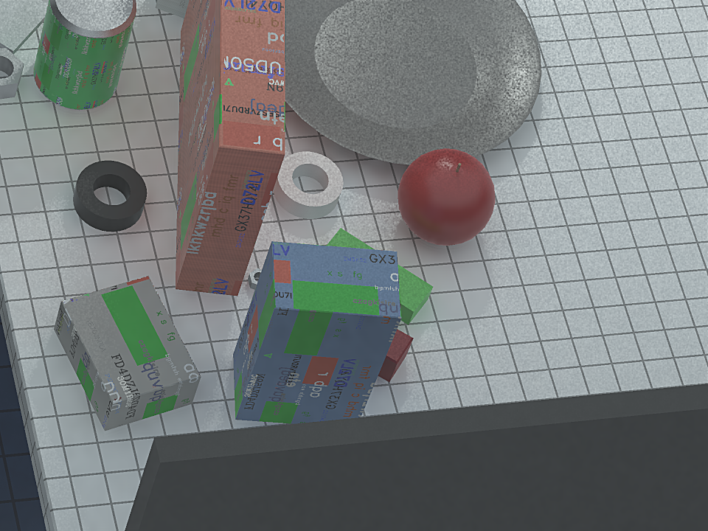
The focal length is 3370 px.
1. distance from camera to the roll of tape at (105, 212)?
About 9.3ft.
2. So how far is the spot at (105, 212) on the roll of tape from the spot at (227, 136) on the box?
approx 0.7ft
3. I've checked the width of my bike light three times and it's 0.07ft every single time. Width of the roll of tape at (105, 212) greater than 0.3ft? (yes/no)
No
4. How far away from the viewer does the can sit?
Somewhere near 9.3ft.
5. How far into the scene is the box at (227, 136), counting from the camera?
Close to 8.7ft.
